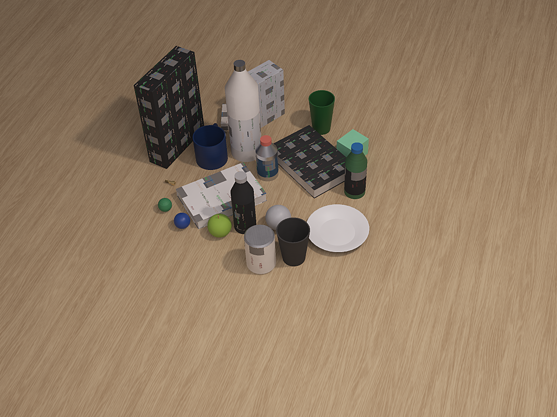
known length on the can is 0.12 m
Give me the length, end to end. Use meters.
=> 0.12 m
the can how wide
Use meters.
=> 0.07 m
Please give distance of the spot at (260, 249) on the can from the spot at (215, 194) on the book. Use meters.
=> 0.28 m
